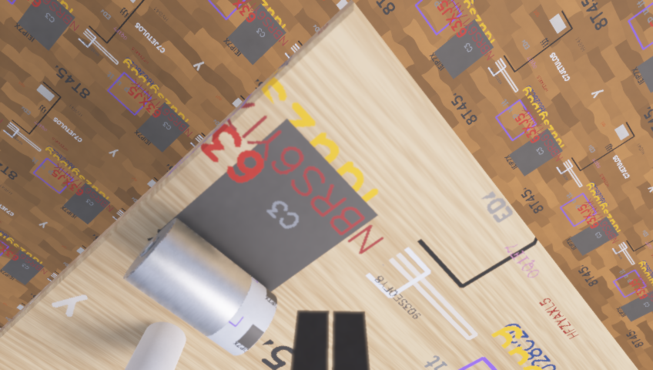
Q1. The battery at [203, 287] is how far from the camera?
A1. 6.8 inches

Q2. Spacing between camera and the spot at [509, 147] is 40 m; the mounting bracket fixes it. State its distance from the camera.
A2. About 39.5 inches, going by the photo. Is 40 m a typo?

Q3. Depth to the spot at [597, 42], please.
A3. 35.1 inches

